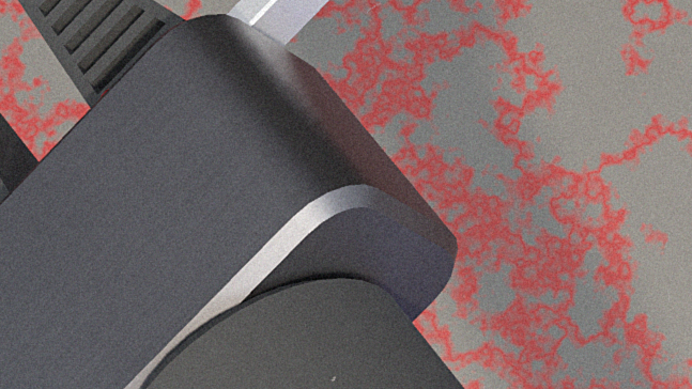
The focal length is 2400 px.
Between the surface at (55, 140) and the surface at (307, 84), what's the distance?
124.6 cm
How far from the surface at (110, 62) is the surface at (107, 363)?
6.3 cm
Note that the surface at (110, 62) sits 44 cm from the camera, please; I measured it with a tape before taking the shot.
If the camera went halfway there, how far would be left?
22 cm
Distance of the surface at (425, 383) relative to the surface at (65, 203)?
7.4 cm
